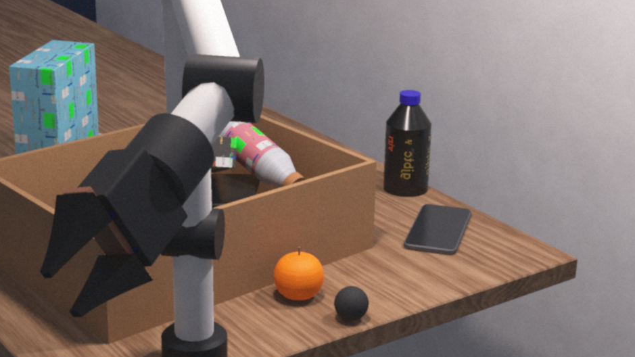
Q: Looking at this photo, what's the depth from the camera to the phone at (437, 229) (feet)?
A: 5.4 ft.
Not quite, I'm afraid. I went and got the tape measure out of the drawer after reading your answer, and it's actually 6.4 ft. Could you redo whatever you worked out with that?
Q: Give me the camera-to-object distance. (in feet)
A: 6.4 ft.
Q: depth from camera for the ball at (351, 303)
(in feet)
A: 5.4 ft.
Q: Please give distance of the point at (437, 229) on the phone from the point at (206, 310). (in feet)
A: 1.8 ft.
